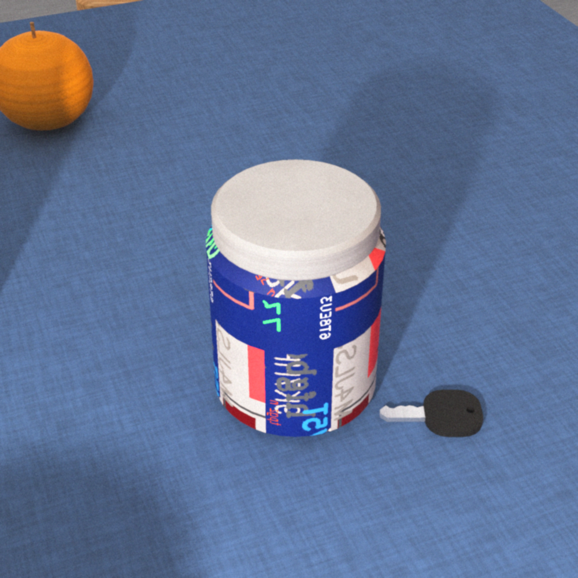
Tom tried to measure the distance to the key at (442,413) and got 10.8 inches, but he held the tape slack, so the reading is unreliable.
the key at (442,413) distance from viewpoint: 18.7 inches.
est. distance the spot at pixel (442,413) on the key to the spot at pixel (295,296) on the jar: 4.4 inches.
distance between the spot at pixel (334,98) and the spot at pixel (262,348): 13.1 inches.
